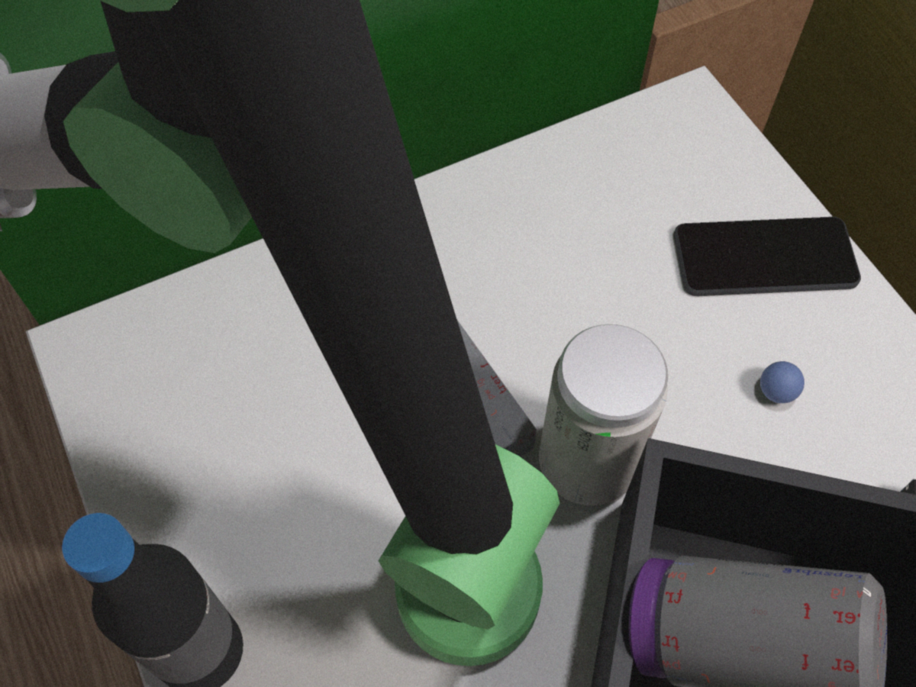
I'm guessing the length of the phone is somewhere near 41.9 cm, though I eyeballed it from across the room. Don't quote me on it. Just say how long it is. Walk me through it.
Depth ≈ 84.3 cm
Opposite edges: (679, 260), (853, 252)
Apparent size = √((853 − 679)² + (260 − 252)²) = 174 px
Focal length ≈ 1000 px
True size = depth × apparent size / focal length = 84.3 × 174 / 1000 = 14.7 cm
